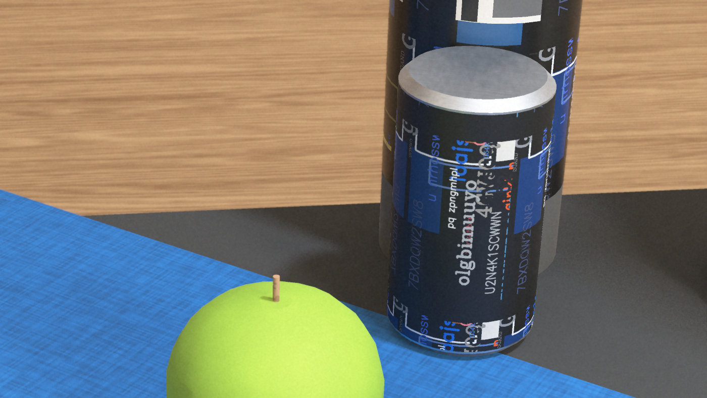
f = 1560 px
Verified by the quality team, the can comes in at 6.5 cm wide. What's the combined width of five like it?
That comes to 32.5 cm.
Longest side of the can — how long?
13.4 cm.
